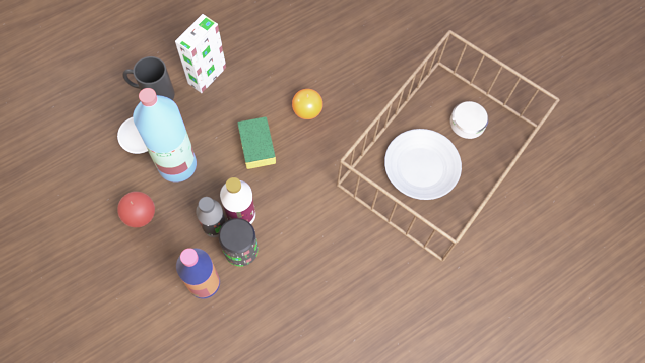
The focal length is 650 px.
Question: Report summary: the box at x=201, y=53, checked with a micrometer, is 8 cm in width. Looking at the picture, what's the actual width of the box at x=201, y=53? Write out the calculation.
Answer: True span = 8.0 cm (from the question)
So the width is 8.0 cm.
